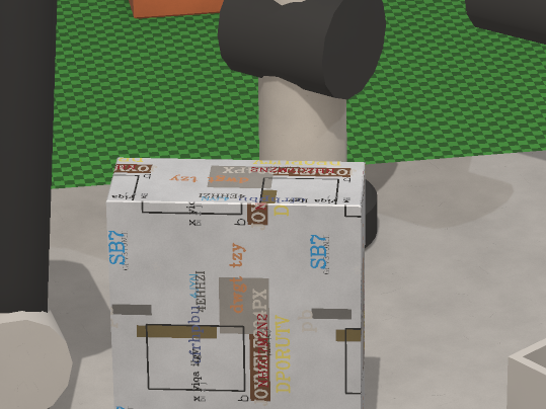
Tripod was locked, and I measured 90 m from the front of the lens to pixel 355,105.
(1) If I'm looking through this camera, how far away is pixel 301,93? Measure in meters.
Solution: It's about 2.2 m away.
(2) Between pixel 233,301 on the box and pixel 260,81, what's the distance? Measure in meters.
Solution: About 0.3 m apart.
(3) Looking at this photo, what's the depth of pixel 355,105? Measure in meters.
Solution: Roughly 4.4 m. The 90 m figure must have the wrong number or unit.
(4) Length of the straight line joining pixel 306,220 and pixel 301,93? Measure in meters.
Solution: 0.3 m
